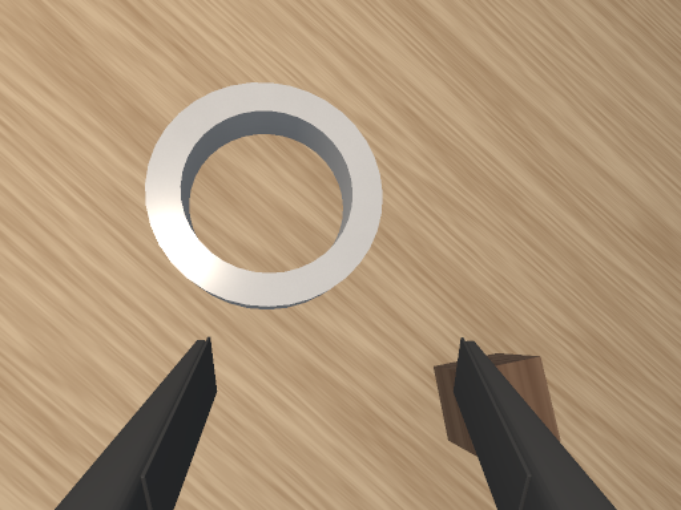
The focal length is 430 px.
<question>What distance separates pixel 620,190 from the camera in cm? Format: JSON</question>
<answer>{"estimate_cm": 25.7}</answer>
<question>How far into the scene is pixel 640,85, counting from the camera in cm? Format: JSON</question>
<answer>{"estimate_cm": 27.4}</answer>
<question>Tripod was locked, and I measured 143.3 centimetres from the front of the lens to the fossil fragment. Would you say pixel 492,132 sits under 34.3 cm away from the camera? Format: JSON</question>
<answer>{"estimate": true}</answer>
